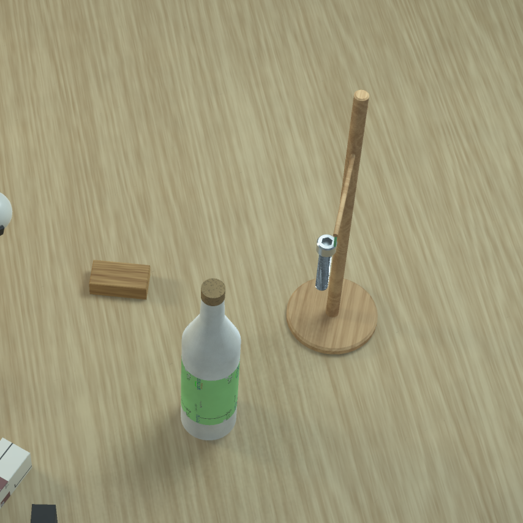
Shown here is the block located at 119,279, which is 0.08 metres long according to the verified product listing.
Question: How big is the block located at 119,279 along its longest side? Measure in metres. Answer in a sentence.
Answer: The longest visible dimension of the block located at 119,279 is 0.08 metres.

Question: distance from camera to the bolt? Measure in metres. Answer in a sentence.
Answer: The z-distance from the camera to the bolt is 2 metres.

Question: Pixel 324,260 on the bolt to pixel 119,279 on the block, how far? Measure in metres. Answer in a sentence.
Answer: The straight-line distance between pixel 324,260 on the bolt and pixel 119,279 on the block is 0.4 metres.

